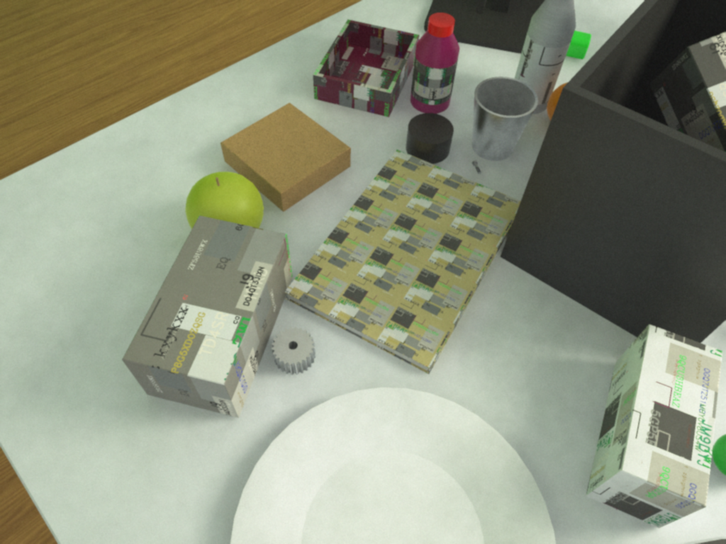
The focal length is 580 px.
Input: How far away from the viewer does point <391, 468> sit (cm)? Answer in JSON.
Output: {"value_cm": 48.7}
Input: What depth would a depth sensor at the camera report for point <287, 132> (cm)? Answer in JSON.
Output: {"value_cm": 68}
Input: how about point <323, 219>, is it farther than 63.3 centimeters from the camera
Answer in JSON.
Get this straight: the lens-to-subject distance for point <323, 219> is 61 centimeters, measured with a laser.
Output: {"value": false}
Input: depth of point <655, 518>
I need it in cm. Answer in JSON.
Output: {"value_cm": 43.1}
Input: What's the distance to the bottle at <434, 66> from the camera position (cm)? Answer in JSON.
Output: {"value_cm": 65.4}
